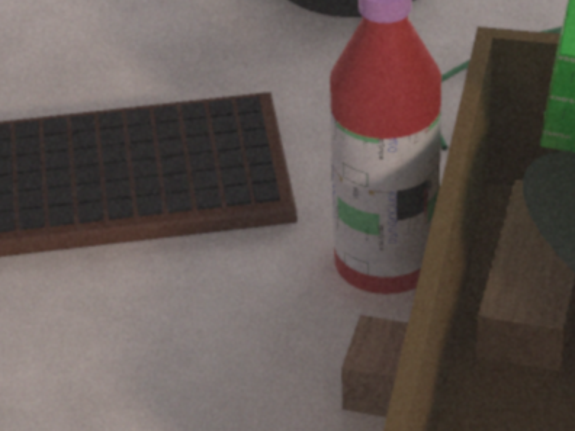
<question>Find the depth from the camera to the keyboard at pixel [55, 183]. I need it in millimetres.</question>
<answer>1270 millimeters.</answer>
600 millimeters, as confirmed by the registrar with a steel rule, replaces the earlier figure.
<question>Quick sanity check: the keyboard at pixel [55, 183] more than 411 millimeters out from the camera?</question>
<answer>Yep.</answer>
